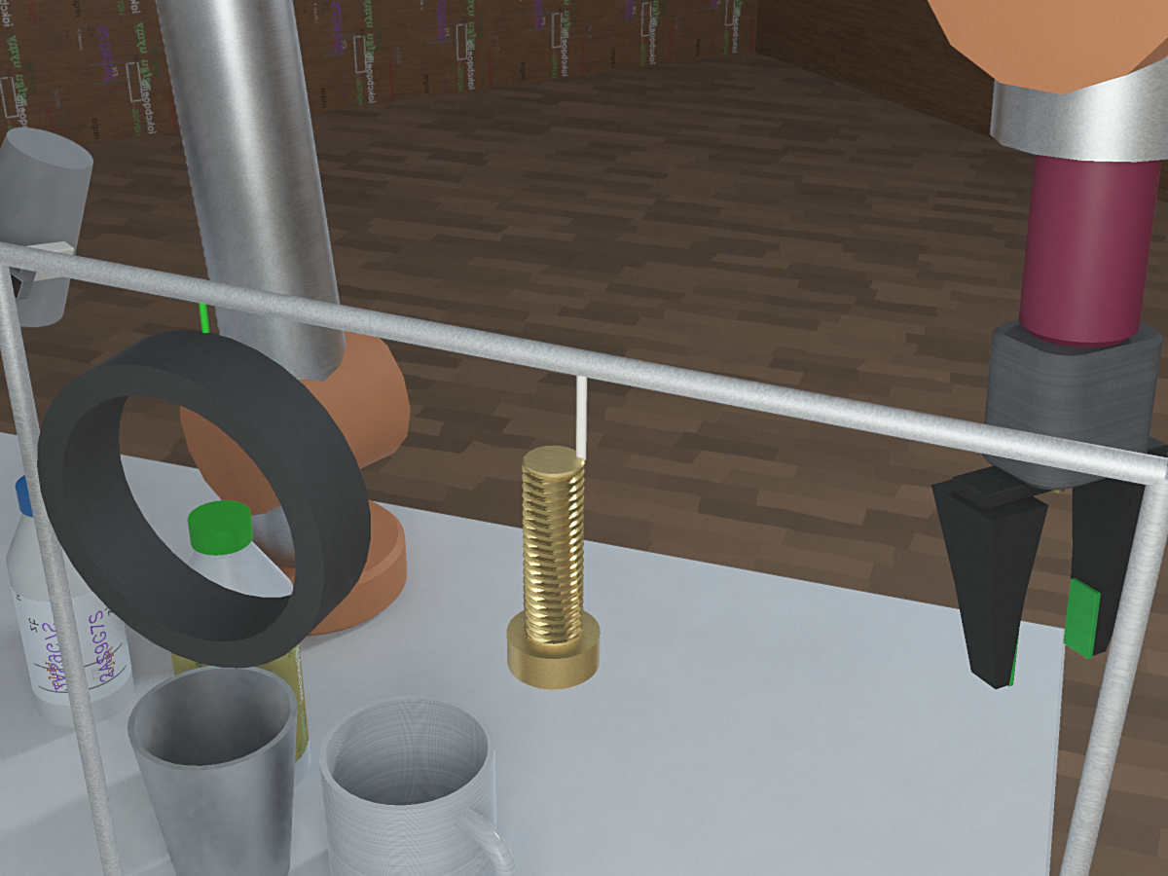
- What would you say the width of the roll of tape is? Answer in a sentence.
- For the roll of tape, the width is 9 centimeters.
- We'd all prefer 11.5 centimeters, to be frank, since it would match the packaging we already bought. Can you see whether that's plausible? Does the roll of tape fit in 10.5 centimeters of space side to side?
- Yes
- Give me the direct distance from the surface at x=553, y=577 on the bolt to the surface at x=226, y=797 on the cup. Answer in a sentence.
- The surface at x=553, y=577 on the bolt and the surface at x=226, y=797 on the cup are 34.2 centimeters apart.
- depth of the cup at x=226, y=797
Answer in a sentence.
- Along the camera's viewing axis, the cup at x=226, y=797 is 65.3 centimeters out.
